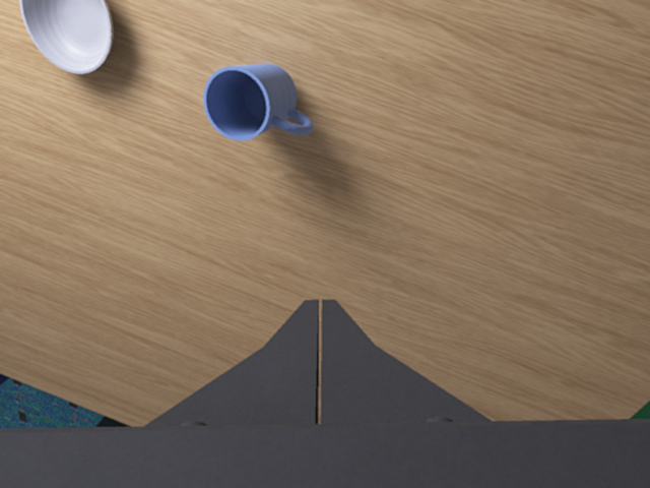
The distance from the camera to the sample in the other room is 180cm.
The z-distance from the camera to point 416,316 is 54.7cm.
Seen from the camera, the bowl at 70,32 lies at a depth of 46.2cm.
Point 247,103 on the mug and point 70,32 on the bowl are 23.4cm apart.
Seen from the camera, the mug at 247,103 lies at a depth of 45.7cm.
